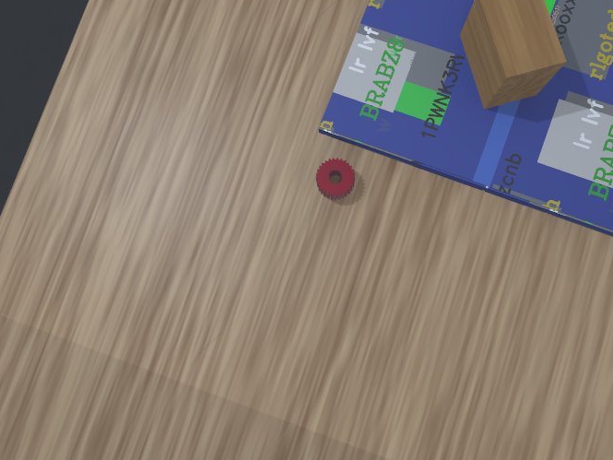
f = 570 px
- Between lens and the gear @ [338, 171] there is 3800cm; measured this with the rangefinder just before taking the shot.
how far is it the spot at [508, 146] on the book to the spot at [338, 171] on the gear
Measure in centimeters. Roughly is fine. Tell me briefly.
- Close to 10cm.
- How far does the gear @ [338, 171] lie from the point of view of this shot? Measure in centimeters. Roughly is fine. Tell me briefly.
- I think there's been a mix-up: it looks like 35cm, not 3800cm.
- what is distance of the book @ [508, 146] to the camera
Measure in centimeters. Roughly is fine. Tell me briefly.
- Roughly 35cm from the viewpoint.
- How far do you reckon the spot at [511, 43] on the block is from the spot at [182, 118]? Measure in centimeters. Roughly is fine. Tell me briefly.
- Looks like 20cm.
